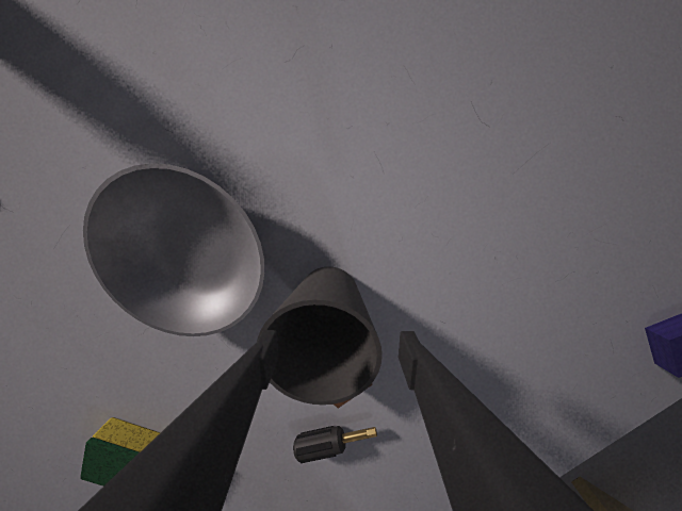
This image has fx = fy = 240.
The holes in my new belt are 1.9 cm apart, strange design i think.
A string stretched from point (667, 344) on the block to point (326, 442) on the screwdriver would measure 32.4 cm.
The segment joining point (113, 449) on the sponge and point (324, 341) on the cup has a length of 26.7 cm.
